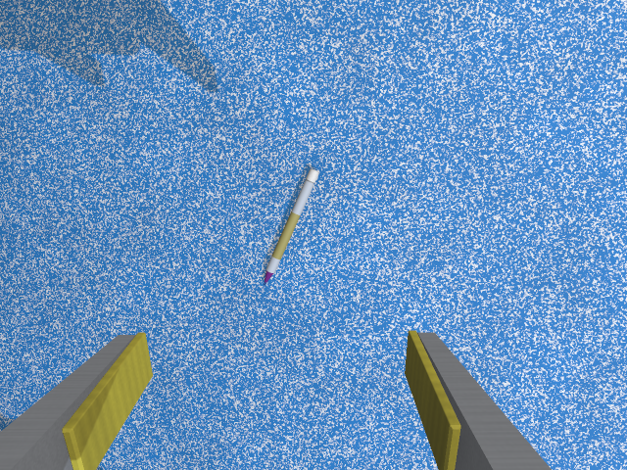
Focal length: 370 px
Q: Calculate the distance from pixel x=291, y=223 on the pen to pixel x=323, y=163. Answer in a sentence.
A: The Euclidean distance from pixel x=291, y=223 on the pen to pixel x=323, y=163 measures 51 mm.
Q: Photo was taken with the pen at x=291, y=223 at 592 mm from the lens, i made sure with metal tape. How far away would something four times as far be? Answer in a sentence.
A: That would be 2368 mm.
